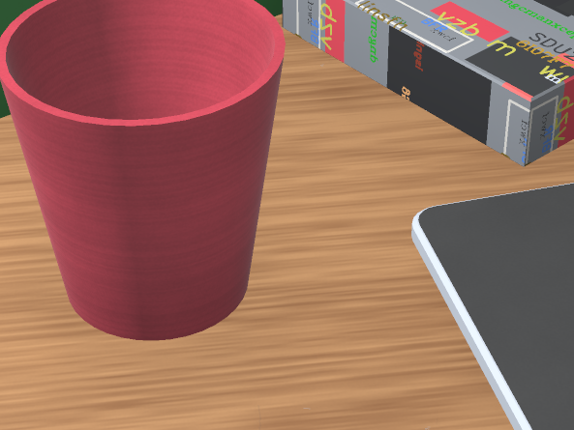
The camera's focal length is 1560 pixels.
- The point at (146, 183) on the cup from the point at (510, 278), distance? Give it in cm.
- 12.7 cm.
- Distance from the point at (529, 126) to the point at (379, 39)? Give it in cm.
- 7.5 cm.
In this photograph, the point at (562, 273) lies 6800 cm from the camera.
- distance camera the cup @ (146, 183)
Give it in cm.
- 43.3 cm.
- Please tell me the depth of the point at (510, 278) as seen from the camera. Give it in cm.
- 49.1 cm.
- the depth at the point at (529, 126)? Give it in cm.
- 54.3 cm.
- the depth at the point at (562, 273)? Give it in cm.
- 6800 cm can't be right. It looks like about 49.3 cm.
